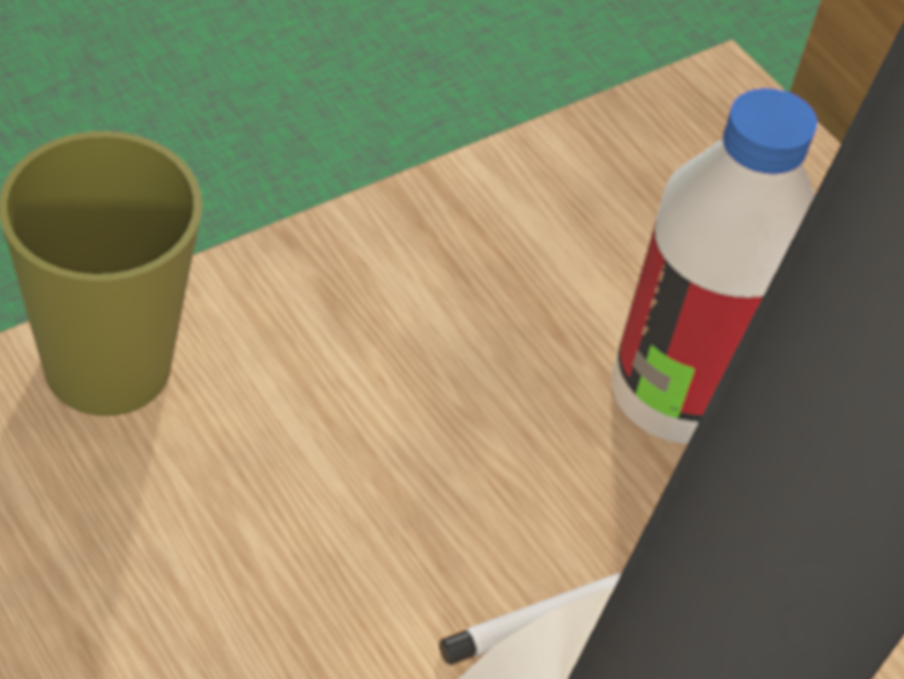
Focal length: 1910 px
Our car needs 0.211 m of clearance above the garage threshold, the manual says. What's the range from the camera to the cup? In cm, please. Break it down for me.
Real span ≈ 6.8 cm
Edges: (23, 295), (193, 247)
Apparent span = sqrt((193 - 23)^2 + (295 - 247)^2) = 177 px
Distance from the camera = focal length * real span / apparent span = 1910 * 6.8 / 177 = 73.4 cm
